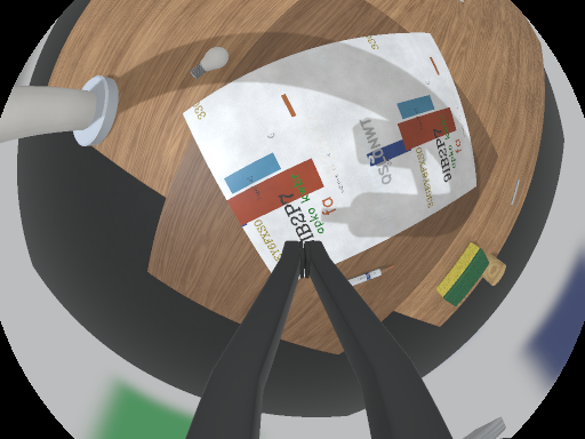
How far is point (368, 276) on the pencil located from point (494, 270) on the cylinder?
266mm
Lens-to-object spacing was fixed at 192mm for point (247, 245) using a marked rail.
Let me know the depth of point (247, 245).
192mm
